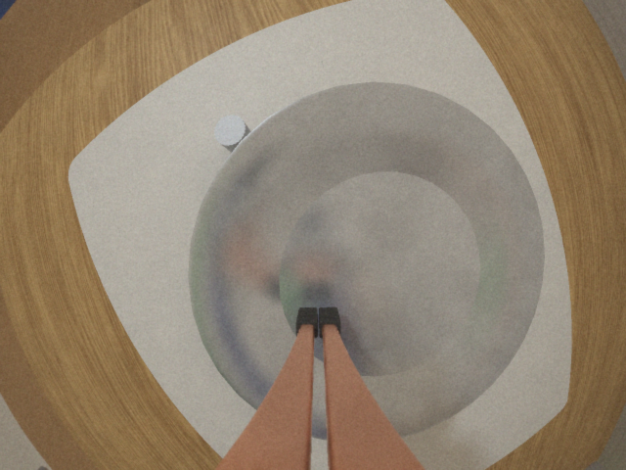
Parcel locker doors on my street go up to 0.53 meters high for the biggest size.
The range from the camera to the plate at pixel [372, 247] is 0.15 meters.
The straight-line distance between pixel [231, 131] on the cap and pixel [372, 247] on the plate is 0.1 meters.
